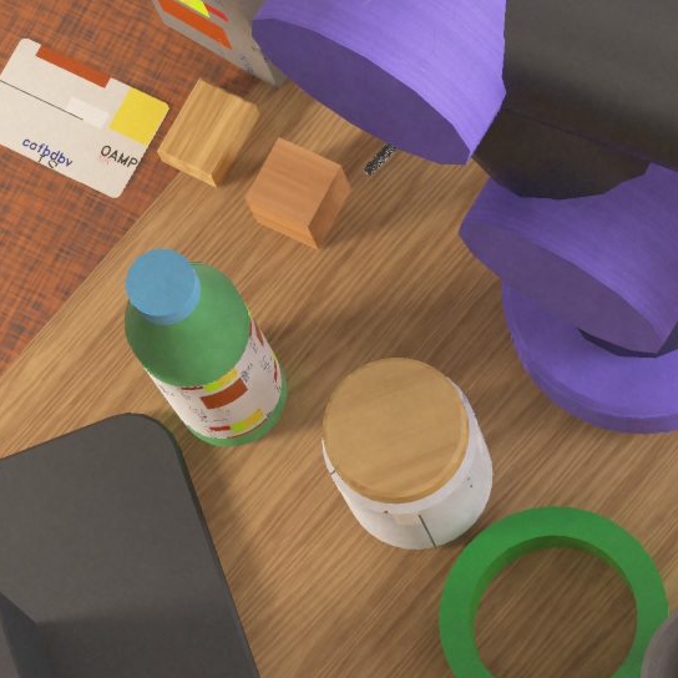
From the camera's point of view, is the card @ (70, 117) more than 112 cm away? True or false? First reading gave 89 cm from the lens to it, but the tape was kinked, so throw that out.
True.
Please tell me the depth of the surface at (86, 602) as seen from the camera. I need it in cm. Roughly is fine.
Around 147 cm.
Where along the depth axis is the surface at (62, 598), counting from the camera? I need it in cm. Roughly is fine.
Around 147 cm.
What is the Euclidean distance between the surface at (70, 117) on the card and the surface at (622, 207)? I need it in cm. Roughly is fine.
Around 38 cm.
